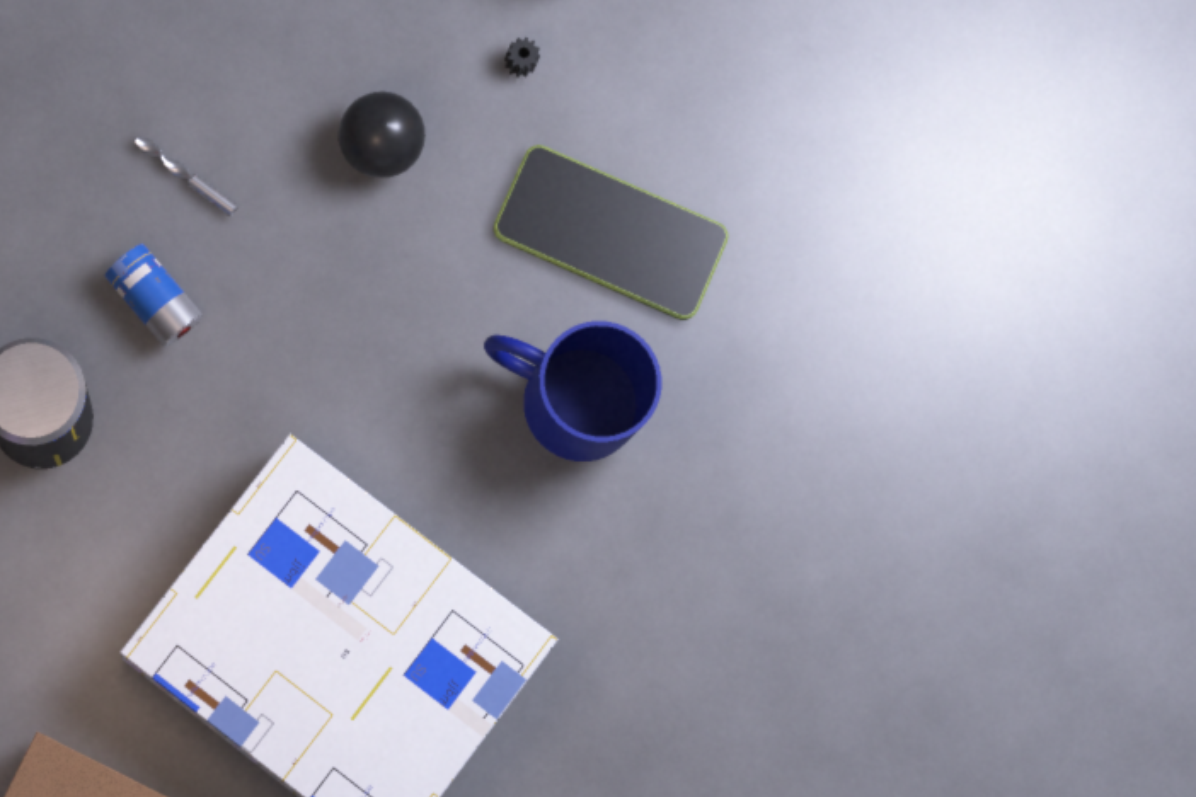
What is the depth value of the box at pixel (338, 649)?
1.77 m

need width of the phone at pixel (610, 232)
0.07 m

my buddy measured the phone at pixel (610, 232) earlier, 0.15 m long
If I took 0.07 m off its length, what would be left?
0.08 m

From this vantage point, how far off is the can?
1.83 m

